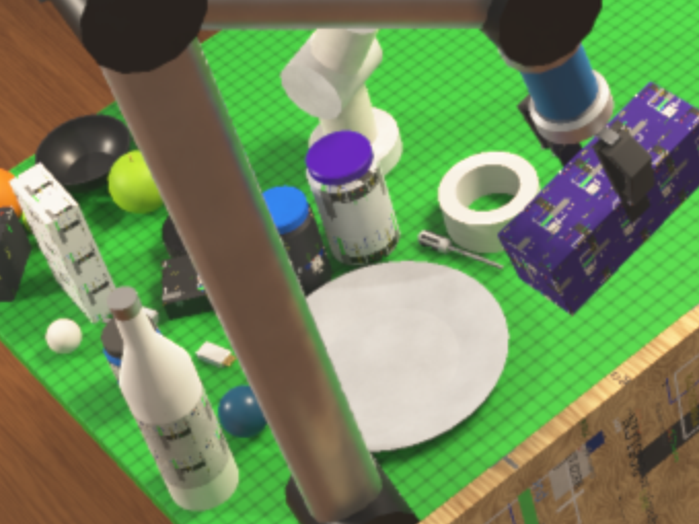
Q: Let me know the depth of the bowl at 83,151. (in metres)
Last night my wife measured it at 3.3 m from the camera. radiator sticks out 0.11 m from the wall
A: 3.3 m
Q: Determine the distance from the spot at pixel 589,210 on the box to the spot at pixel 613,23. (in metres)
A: 1.03 m
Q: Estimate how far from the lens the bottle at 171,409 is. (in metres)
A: 2.6 m
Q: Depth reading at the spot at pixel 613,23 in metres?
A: 3.25 m
